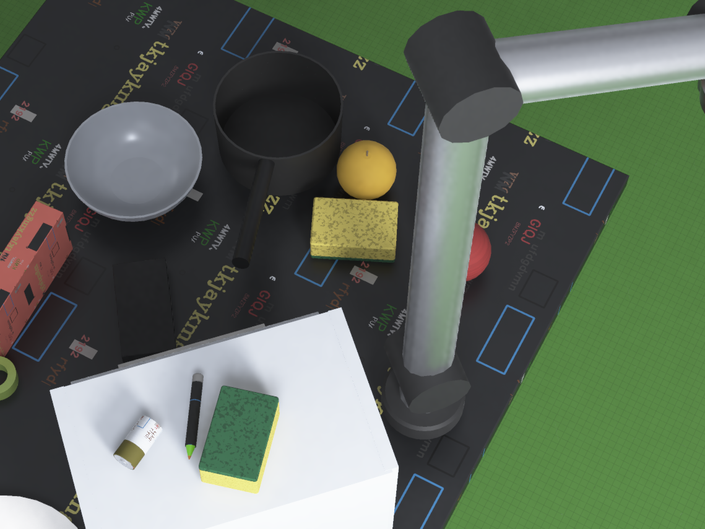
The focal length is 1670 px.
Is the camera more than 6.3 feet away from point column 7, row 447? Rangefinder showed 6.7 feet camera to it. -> Yes
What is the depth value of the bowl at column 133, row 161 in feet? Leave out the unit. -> 7.3
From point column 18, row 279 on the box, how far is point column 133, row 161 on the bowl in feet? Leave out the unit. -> 0.9
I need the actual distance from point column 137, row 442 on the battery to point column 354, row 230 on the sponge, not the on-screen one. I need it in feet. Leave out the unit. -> 1.9
